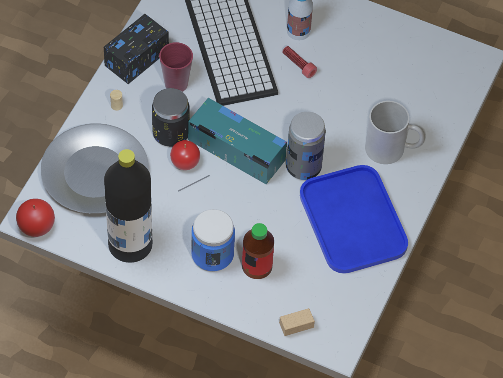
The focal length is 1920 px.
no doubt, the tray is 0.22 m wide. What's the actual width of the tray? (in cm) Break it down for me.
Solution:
Actual size ≈ 22.0 cm, as given
So the width is 22.0 cm.
